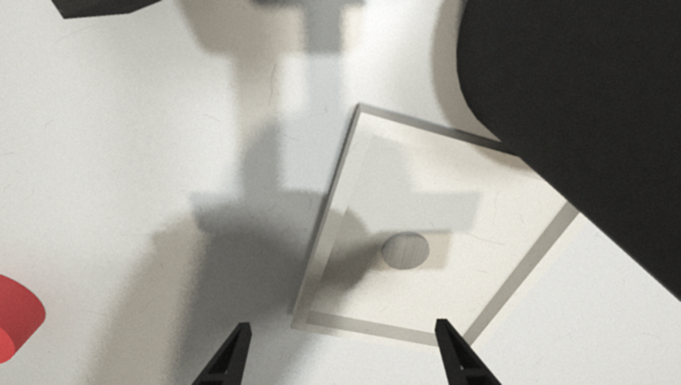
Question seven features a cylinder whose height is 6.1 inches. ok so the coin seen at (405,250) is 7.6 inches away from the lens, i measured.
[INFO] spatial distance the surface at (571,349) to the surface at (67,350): 15.6 inches
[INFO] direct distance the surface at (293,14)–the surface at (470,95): 3.2 inches
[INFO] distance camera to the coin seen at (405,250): 7.6 inches
